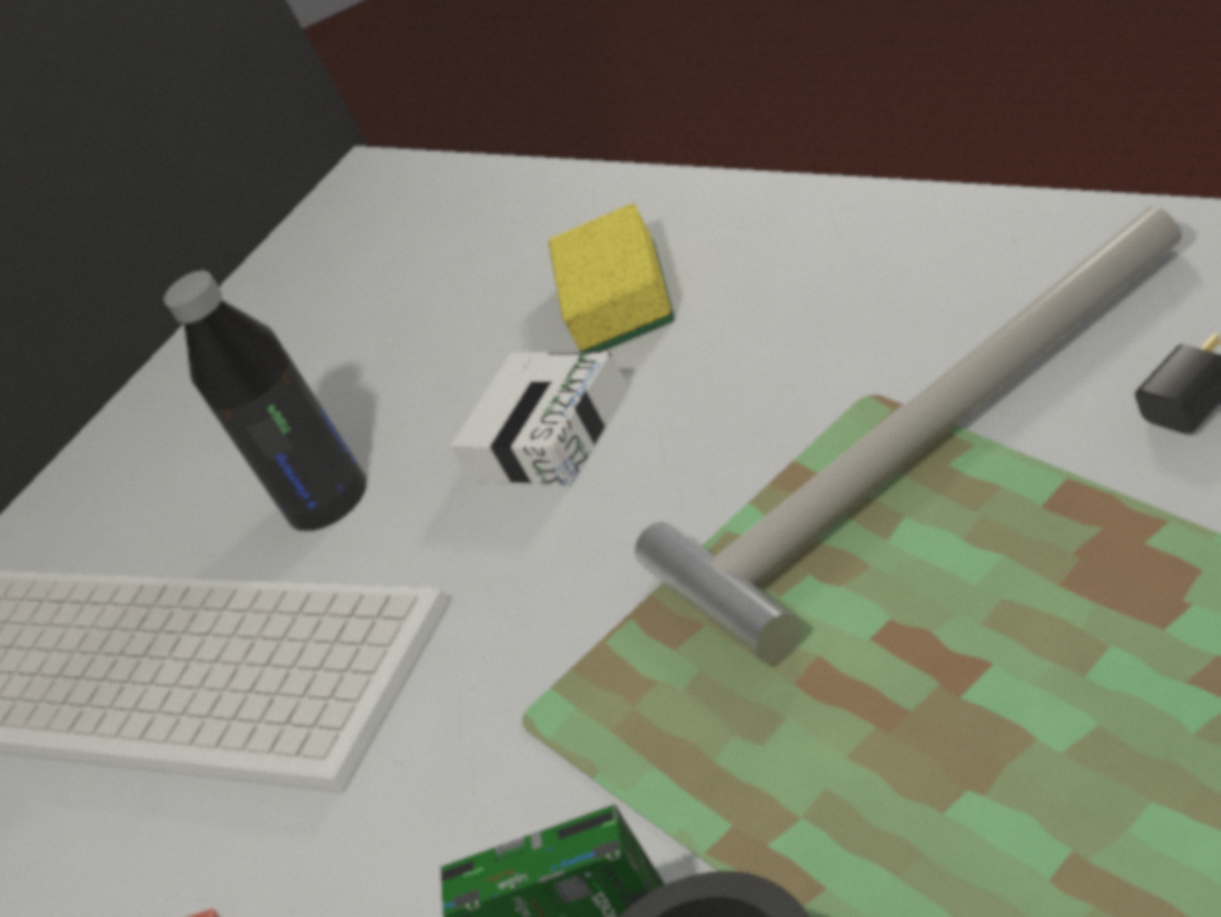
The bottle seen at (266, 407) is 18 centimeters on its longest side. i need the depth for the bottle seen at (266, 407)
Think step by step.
Physical size ~ 18.0 cm (from the question)
Endpoints: (180, 278), (340, 518)
Apparent size = sqrt((340 - 180)**2 + (518 - 278)**2) = 288 px
Focal length ~ 2070 px
Distance from the camera = focal length * physical size / apparent size = 2070 * 18.0 / 288 = 129.4 cm
